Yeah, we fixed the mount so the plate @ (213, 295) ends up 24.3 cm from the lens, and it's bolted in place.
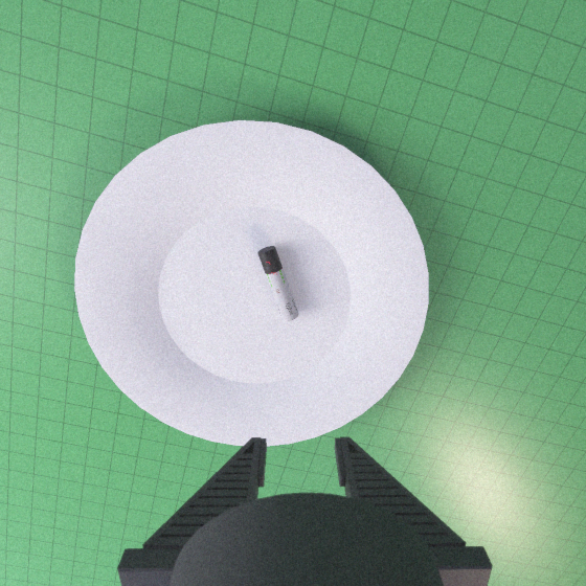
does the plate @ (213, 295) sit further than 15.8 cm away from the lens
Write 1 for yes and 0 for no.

1

